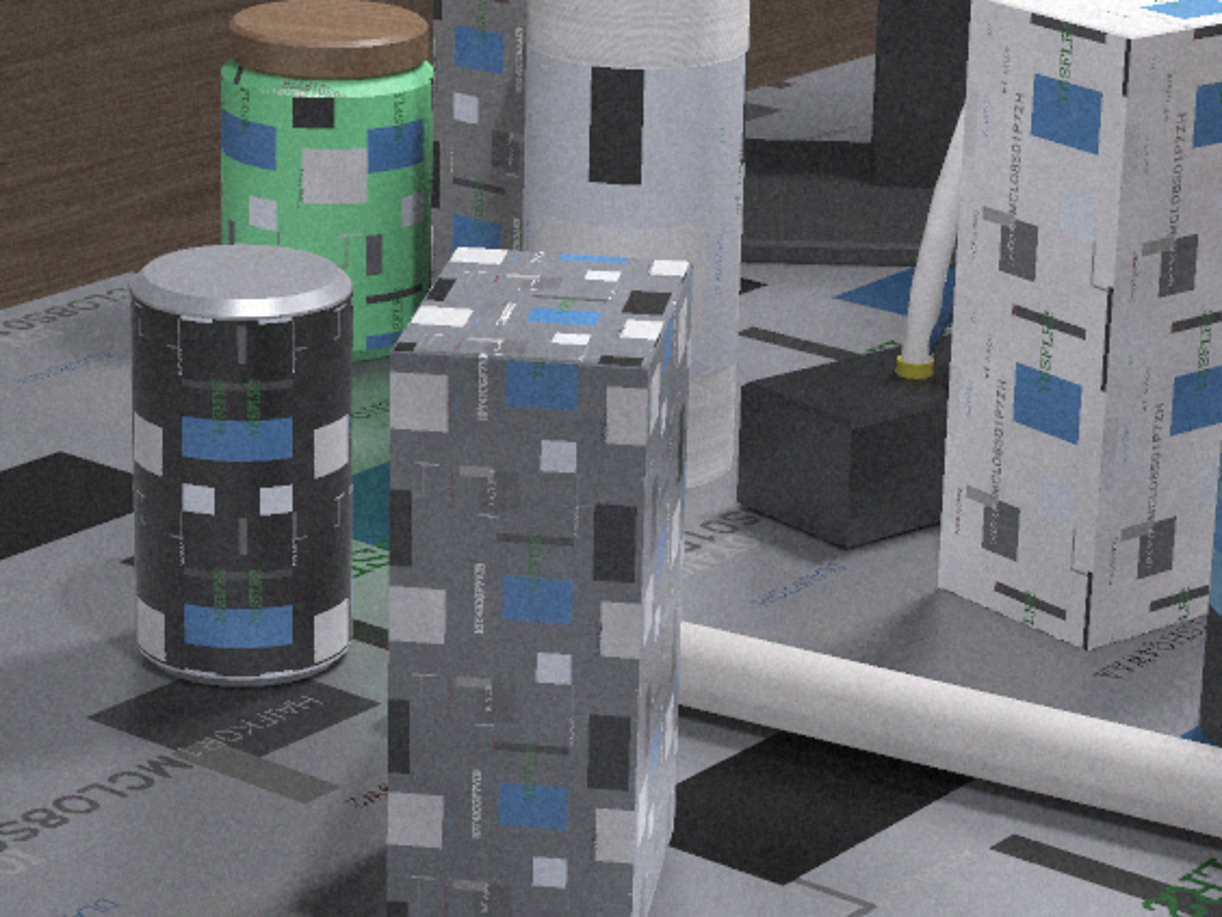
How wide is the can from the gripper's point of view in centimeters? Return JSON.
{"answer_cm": 6.5}

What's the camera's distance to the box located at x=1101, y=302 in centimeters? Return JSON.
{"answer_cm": 120.3}

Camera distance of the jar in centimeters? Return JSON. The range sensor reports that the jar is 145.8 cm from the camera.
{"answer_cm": 145.8}

